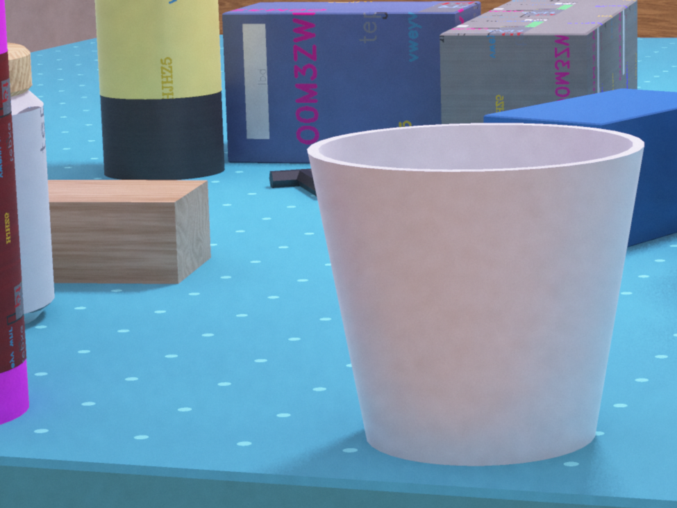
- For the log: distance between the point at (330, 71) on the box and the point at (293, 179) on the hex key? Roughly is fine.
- 0.09 meters.
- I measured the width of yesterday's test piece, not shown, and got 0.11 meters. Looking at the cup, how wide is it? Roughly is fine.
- 0.08 meters.
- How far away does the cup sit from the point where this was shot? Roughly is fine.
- 0.58 meters.
